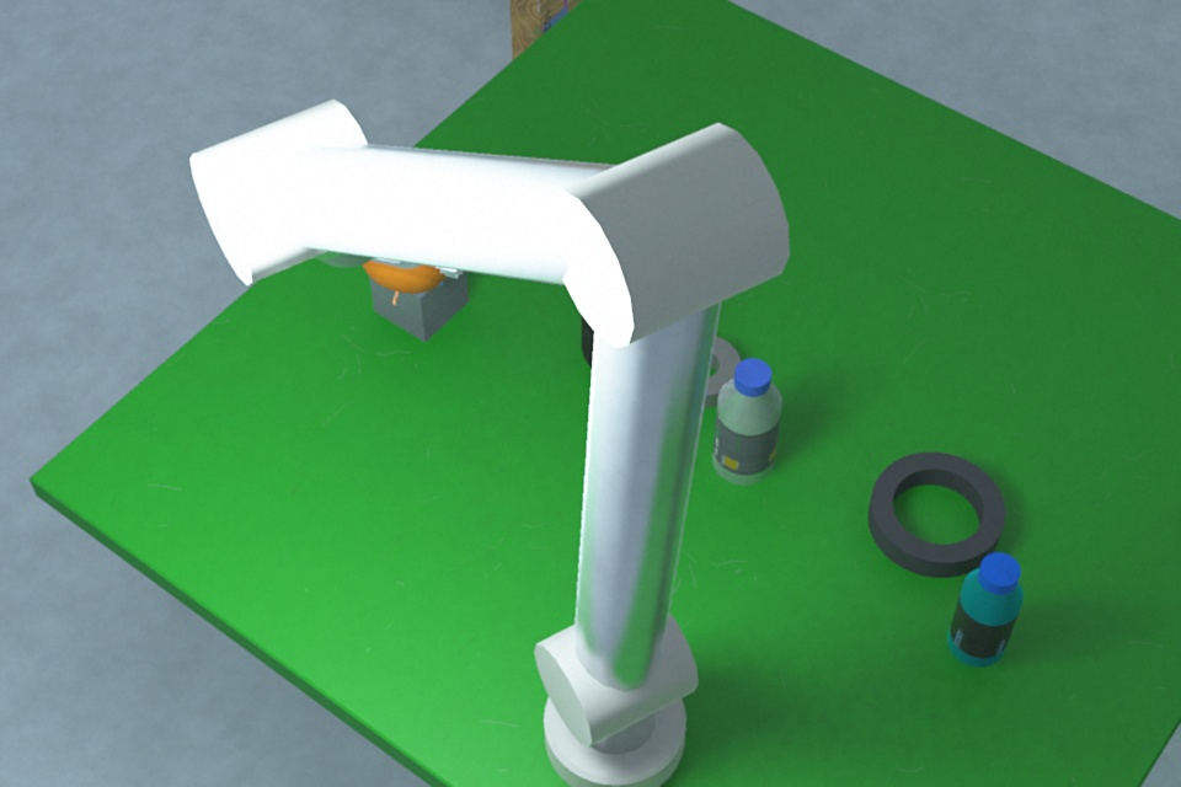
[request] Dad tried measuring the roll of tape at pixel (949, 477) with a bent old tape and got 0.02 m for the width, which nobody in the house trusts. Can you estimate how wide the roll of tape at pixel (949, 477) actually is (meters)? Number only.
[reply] 0.11
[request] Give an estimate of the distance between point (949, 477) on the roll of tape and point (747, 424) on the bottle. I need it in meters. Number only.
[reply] 0.19
